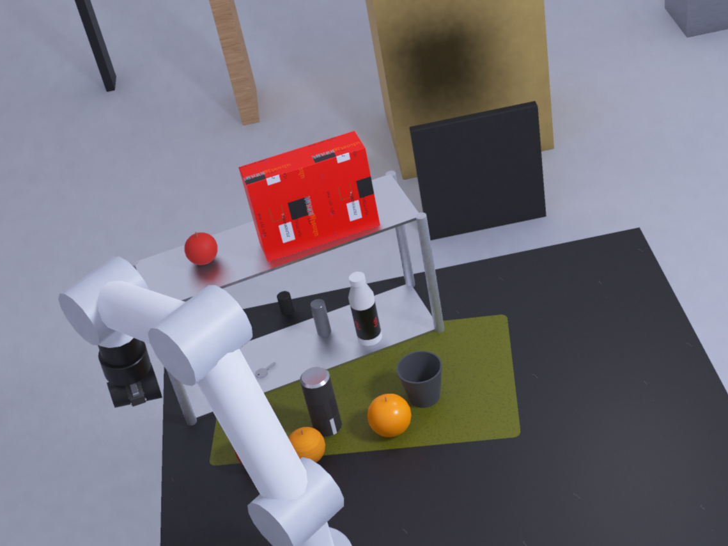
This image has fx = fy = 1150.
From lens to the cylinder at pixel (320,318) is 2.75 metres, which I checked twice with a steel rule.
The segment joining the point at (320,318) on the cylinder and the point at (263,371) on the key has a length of 0.19 metres.
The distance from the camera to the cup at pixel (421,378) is 2.6 metres.
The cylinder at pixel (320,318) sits 2.75 metres from the camera.
